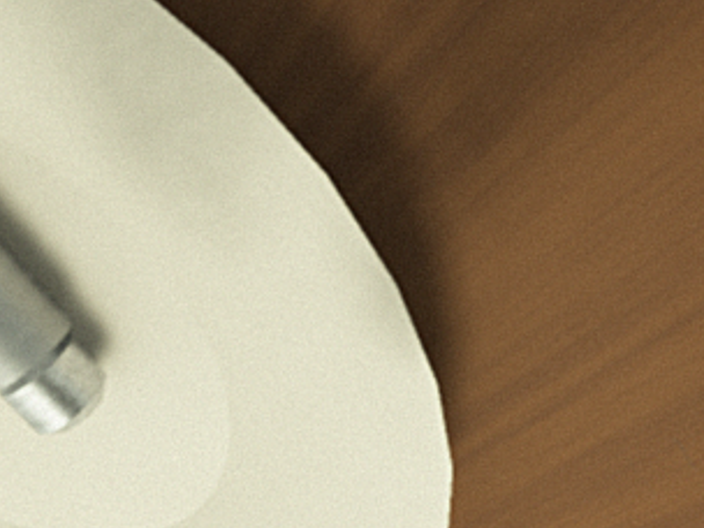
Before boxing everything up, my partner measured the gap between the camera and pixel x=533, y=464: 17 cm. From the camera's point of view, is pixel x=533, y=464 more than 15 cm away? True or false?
true
